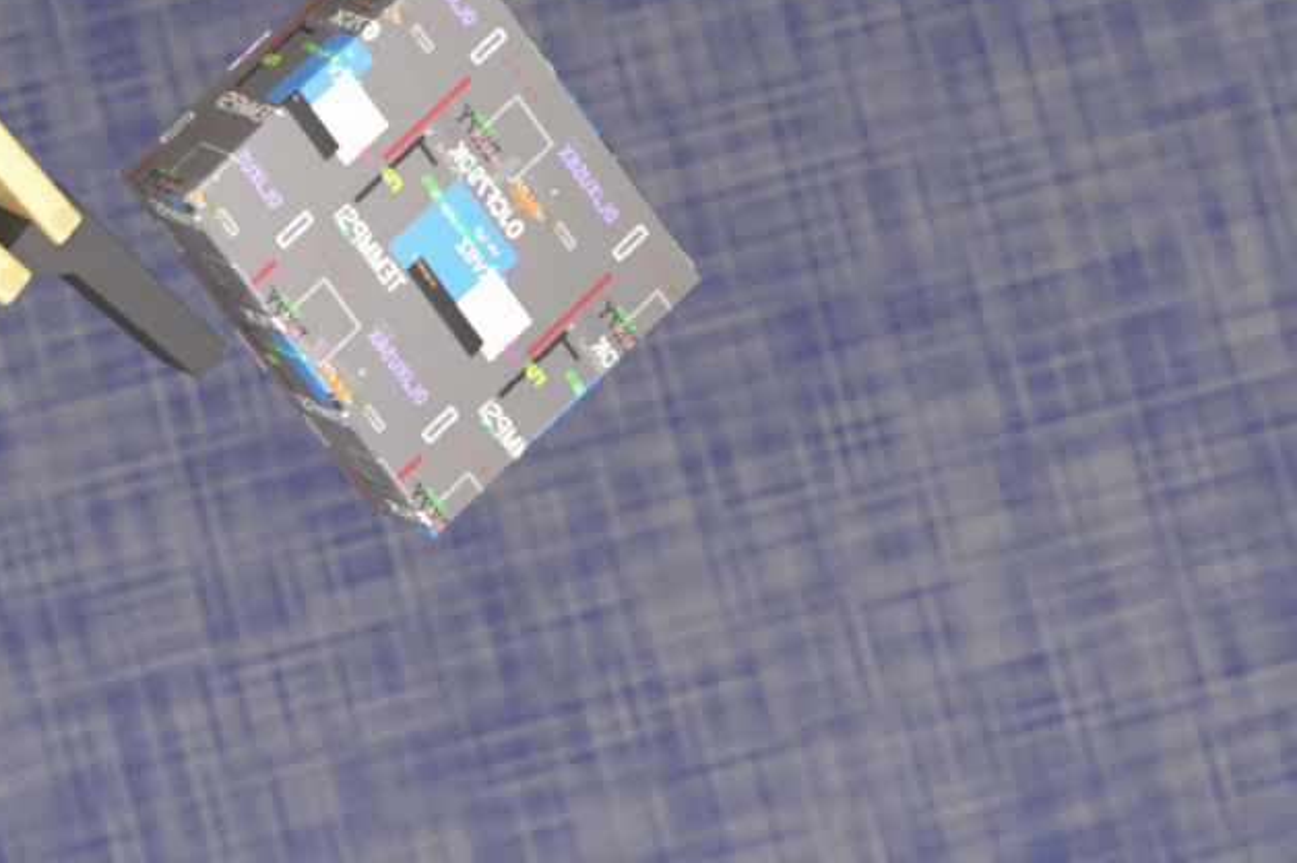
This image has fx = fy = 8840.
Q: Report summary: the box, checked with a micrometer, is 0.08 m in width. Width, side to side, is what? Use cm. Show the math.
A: True size ≈ 8.0 cm (from the question)
So the width is 8.0 cm.
